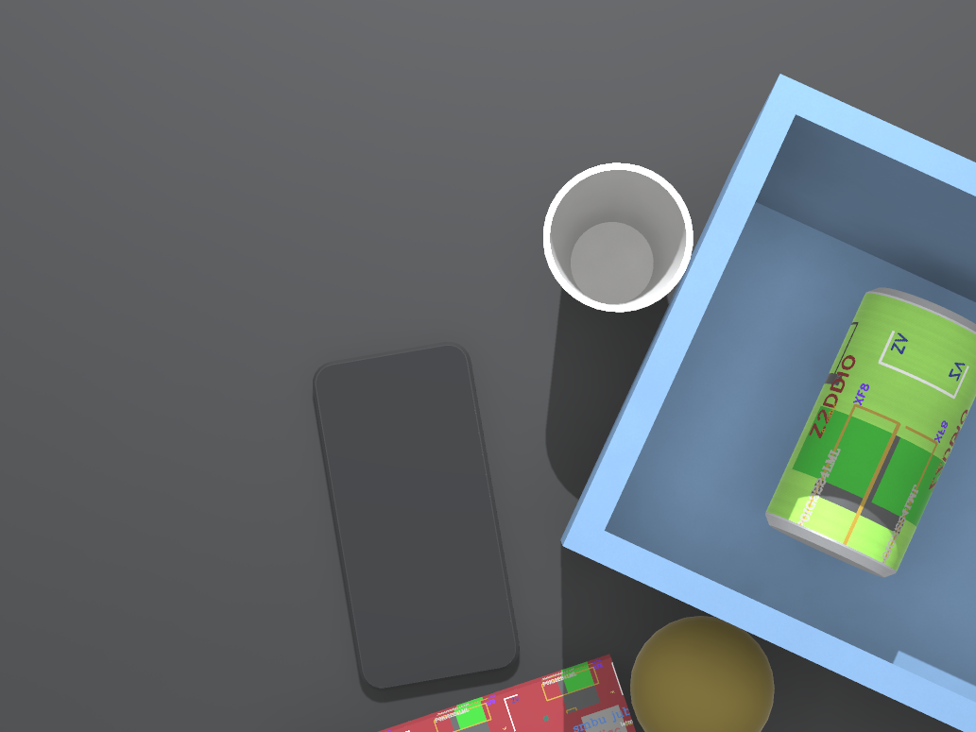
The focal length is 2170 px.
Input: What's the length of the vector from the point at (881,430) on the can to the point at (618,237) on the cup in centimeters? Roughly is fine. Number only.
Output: 16
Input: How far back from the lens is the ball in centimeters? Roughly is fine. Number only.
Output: 97
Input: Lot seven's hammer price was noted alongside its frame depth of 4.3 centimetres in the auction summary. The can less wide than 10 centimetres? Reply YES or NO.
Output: YES
